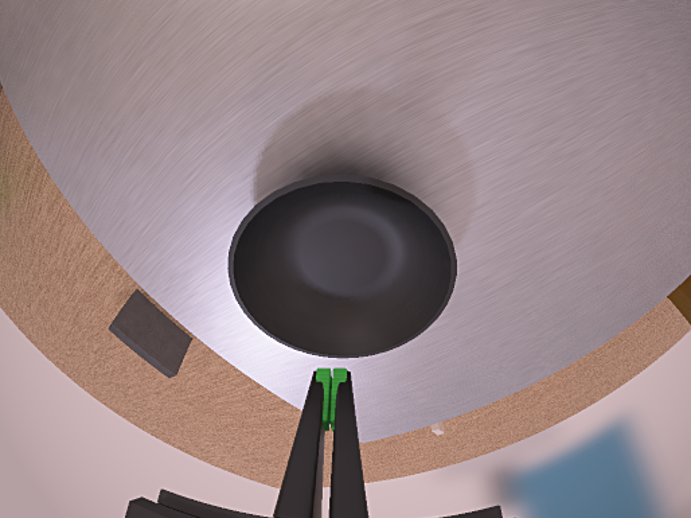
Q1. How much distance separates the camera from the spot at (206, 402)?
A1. Approx. 209.8 centimetres.

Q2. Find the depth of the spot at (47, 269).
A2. Approx. 130.8 centimetres.

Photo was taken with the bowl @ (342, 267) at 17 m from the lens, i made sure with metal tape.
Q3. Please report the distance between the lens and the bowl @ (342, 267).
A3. I think there's been a mix-up: it looks like 17.1 centimetres, not 17 m.

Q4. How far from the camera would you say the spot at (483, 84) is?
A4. Approx. 11.3 centimetres.

